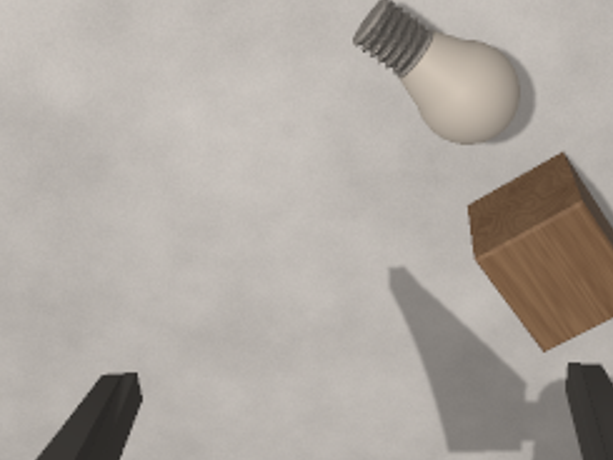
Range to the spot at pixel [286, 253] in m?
0.286m.
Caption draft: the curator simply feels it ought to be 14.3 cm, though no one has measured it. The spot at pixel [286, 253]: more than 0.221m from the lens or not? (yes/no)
Yes.
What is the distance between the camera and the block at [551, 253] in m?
0.236m.
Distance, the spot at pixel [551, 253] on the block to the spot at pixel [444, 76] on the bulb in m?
0.063m.
